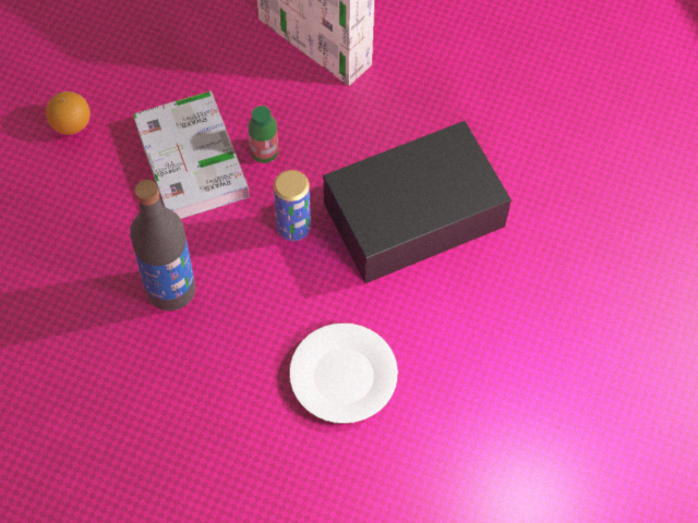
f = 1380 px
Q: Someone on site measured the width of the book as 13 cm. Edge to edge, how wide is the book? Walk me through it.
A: Real size = 13.0 cm (your figure)
There's nothing to calculate: the width is 13.0 cm.
